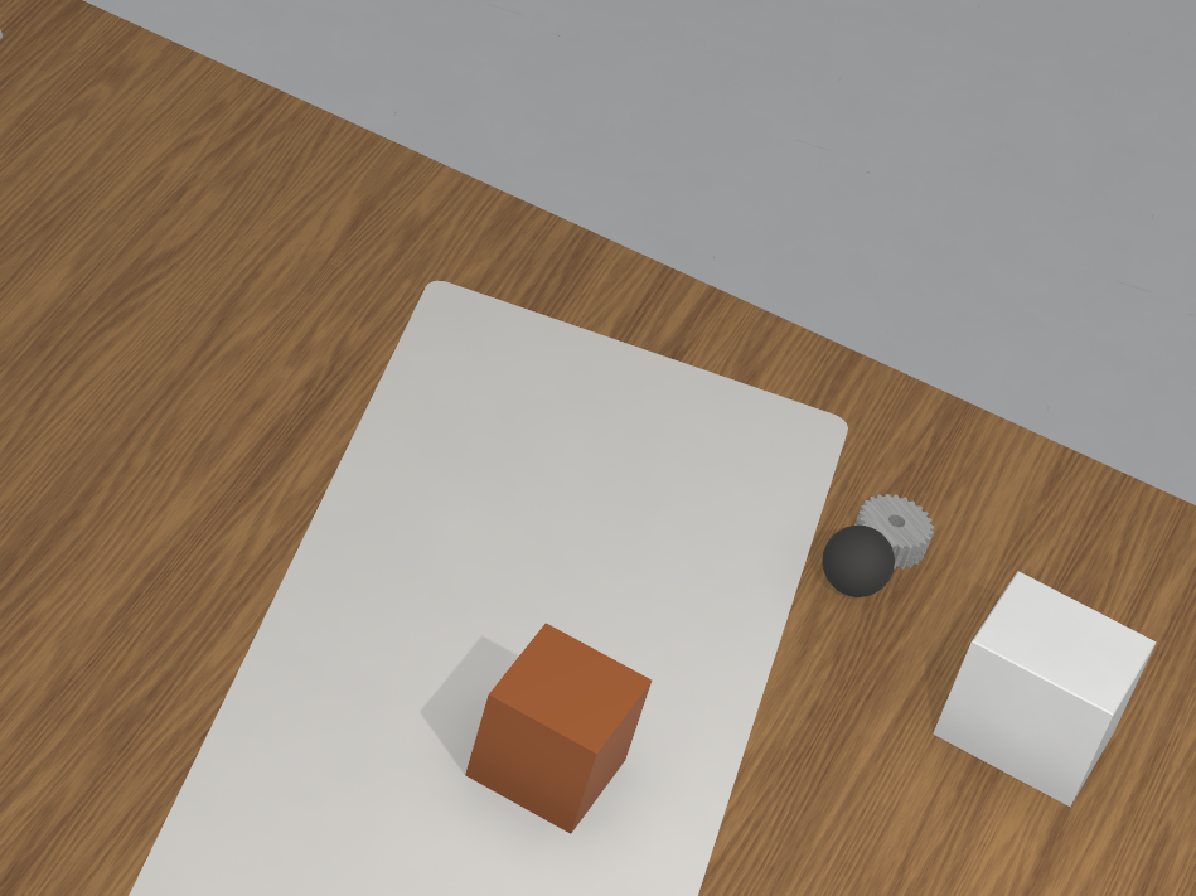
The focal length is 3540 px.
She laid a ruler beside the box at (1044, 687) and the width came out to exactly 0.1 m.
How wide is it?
0.1 m
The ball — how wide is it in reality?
~0.05 m
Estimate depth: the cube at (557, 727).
~2.1 m
